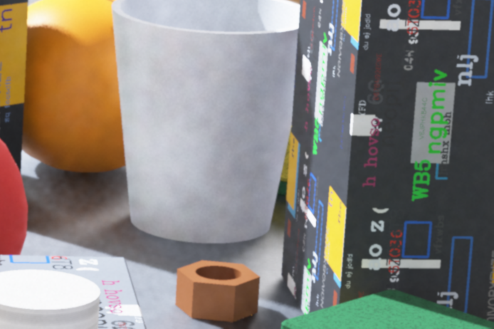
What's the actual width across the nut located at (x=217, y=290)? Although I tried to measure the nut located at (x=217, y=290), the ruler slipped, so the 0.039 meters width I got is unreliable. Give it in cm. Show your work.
Distance ≈ 95.1 cm
Endpoints: (177, 287), (258, 295)
Apparent size = √((258 - 177)² + (295 - 287)²) = 81 px
Focal length ≈ 2690 px
Real size = distance · apparent size / focal length = 95.1 · 81 / 2690 = 2.9 cm
